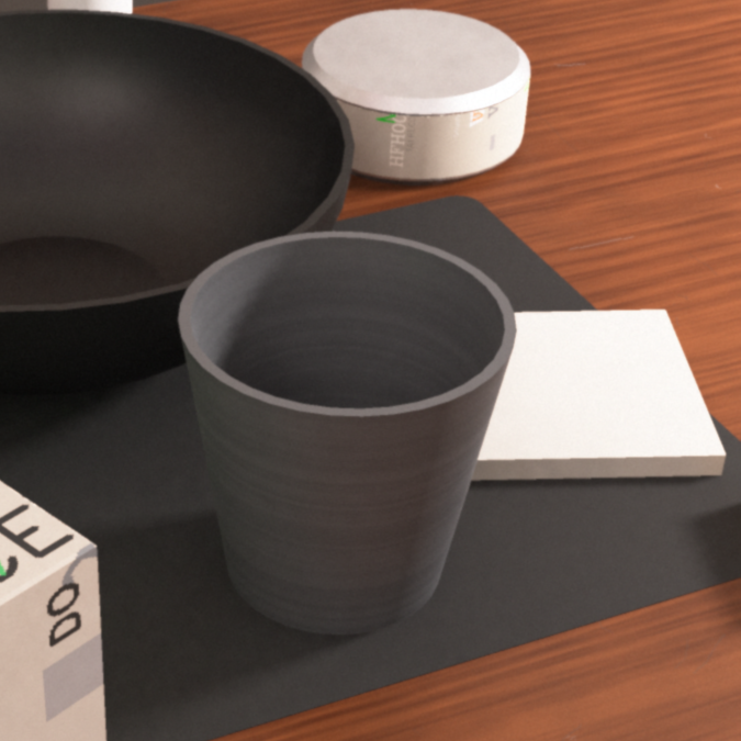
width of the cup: 0.07 meters
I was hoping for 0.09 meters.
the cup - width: 0.07 meters
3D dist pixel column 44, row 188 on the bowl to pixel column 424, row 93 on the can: 0.14 meters
